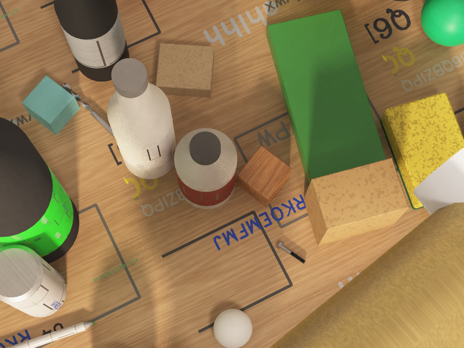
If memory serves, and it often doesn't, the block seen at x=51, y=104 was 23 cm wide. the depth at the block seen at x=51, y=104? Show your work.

True size ≈ 5.2 cm
Edge pixels: (33, 89), (69, 120)
Size in the image = √((69 − 33)² + (120 − 89)²) = 48 px
Focal length ≈ 880 px
Depth = focal length × true size / size in the image = 880 × 5.2 / 48 = 95.3 cm
